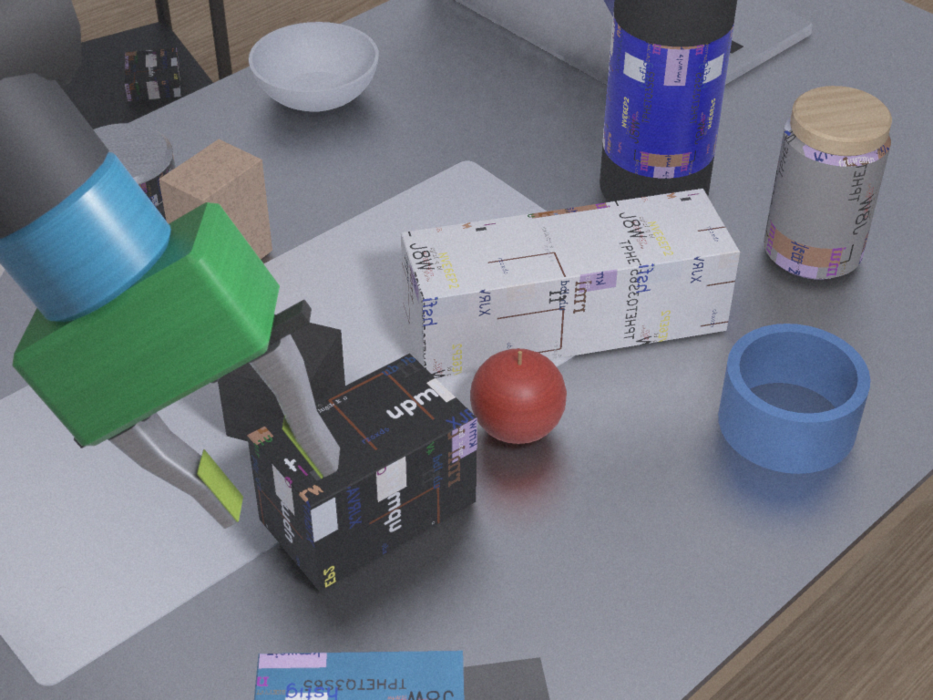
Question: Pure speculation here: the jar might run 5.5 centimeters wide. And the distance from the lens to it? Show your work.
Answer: Real size ≈ 7.3 cm
Endpoints: (776, 169), (877, 194)
Size in pixels = √((877 - 776)² + (194 - 169)²) = 104 px
Focal length ≈ 1450 px
Depth = focal length × real size / size in pixels = 1450 × 7.3 / 104 = 101.8 cm
